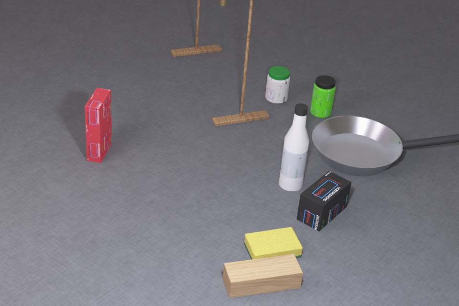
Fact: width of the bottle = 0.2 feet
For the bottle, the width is 0.2 feet.
